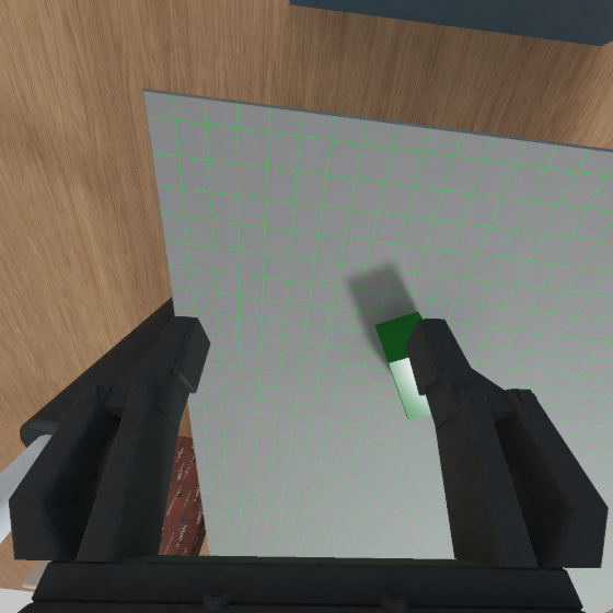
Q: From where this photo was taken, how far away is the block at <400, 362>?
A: 19.5 cm
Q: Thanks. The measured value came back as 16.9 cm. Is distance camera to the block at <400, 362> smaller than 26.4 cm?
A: yes
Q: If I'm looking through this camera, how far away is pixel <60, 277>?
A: 95 cm
